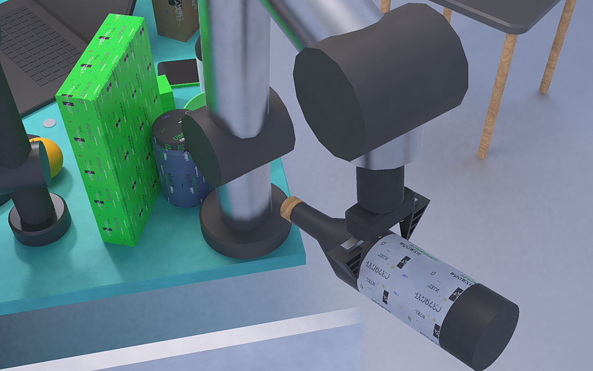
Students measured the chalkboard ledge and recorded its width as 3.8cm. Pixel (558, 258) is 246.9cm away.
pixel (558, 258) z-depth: 246.9cm
